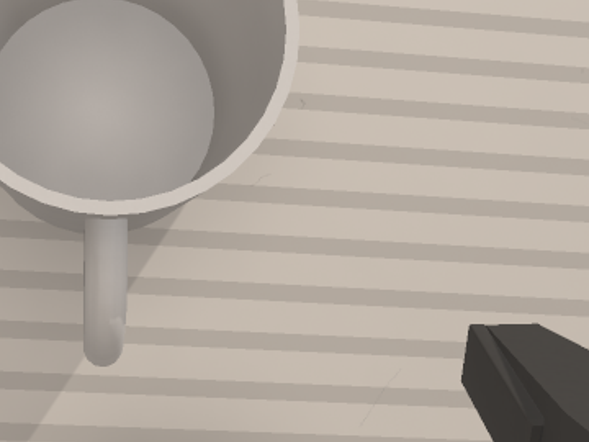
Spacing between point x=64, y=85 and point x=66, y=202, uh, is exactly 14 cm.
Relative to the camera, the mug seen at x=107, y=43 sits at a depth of 35 cm.
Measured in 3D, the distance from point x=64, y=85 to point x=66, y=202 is 14 cm.
